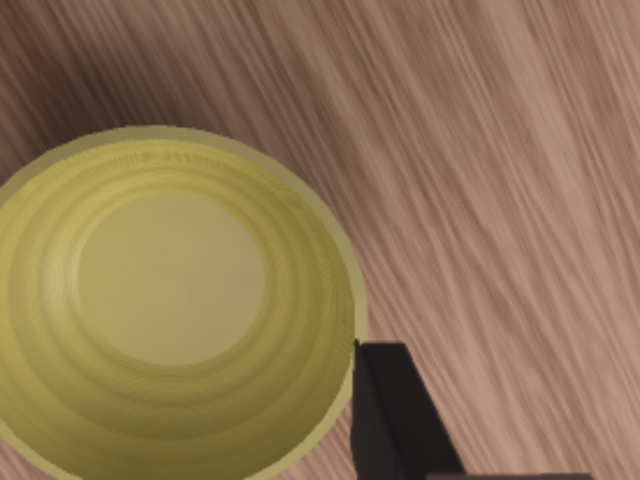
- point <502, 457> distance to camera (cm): 23
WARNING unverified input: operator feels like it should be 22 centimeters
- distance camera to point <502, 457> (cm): 23
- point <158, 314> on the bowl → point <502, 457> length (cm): 11
